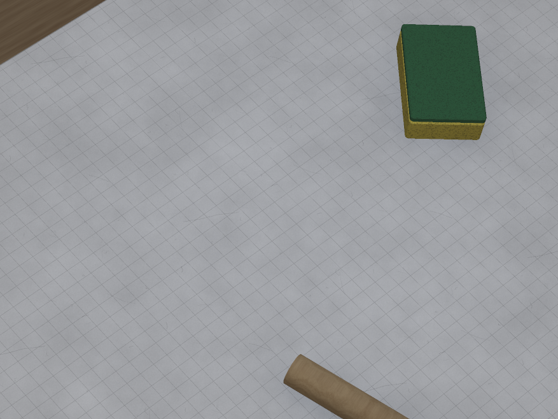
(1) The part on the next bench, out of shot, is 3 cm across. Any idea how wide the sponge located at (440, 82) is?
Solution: Roughly 6 cm
